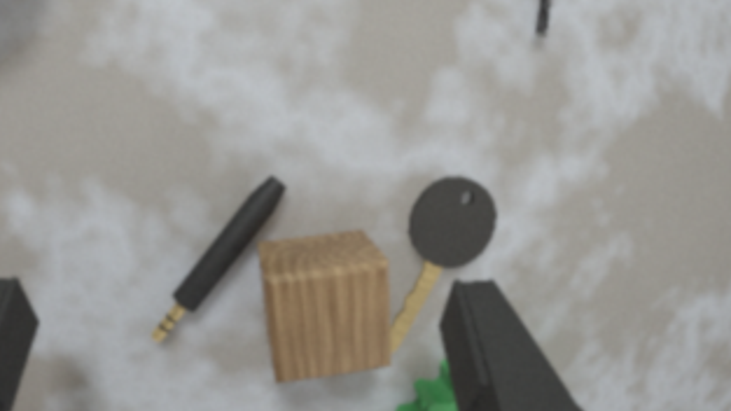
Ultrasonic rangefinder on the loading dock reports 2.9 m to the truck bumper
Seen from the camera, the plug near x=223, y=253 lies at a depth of 0.14 m.
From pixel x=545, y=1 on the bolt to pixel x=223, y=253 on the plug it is 0.113 m.
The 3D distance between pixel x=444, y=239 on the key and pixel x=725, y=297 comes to 0.142 m.
